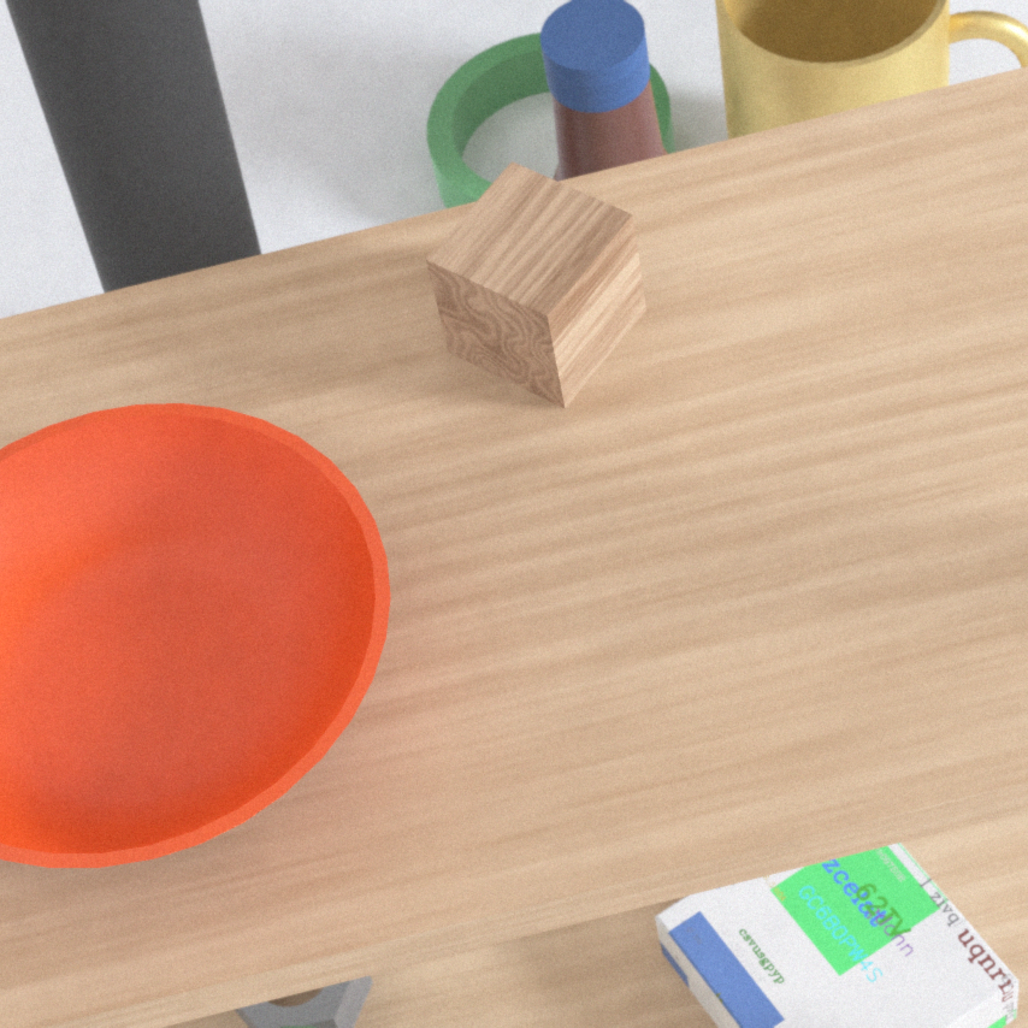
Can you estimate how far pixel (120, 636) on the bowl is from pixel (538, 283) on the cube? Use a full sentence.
Measured in 3D, the distance from pixel (538, 283) on the cube to pixel (120, 636) on the bowl is 11.3 centimeters.
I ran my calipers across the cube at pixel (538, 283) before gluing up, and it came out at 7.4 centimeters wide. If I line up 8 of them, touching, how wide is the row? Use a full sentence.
Going by the figure you gave, it's 59.2 centimeters.
